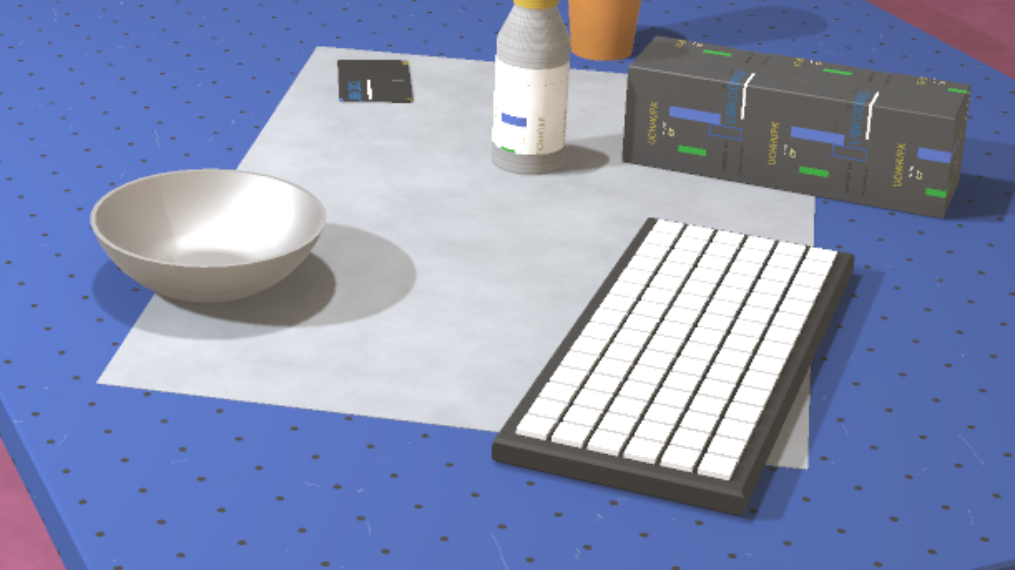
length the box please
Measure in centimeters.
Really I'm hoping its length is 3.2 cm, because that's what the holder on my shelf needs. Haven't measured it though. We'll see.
roughly 22.1 cm

